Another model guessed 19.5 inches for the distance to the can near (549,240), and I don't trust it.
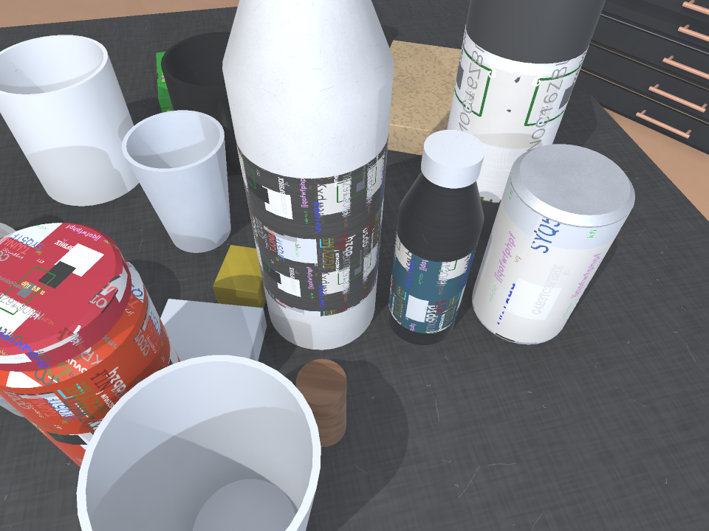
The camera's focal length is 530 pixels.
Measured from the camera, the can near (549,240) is 11 inches away.
